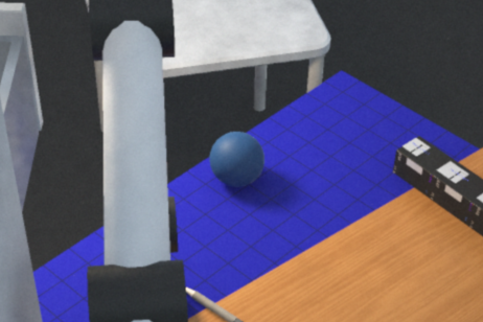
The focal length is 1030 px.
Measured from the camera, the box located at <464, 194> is 121.4cm away.
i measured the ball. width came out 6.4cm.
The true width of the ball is 6.4cm.
